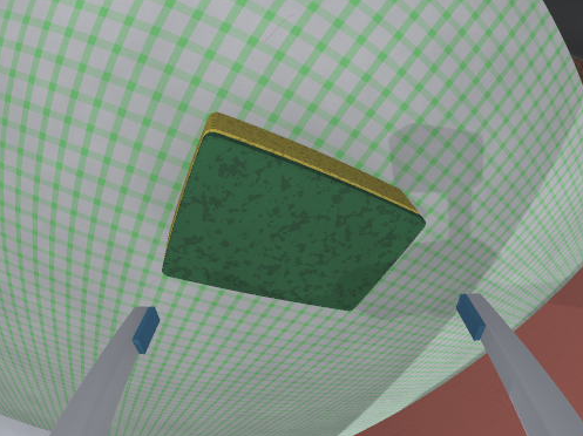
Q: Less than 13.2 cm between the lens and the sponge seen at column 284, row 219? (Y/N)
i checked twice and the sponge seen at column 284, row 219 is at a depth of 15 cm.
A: N
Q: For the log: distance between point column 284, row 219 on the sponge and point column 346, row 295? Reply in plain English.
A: Between point column 284, row 219 on the sponge and point column 346, row 295, the distance is 7.8 cm.
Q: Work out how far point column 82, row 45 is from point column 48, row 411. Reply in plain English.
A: The 3D distance between point column 82, row 45 and point column 48, row 411 comes to 57.6 cm.
